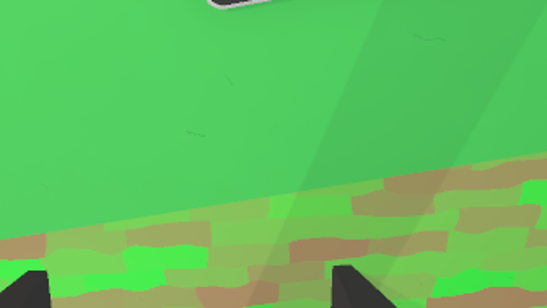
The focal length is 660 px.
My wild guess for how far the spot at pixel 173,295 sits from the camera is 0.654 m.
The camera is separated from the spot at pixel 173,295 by 0.407 m.
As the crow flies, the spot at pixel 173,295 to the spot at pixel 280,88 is 0.147 m.
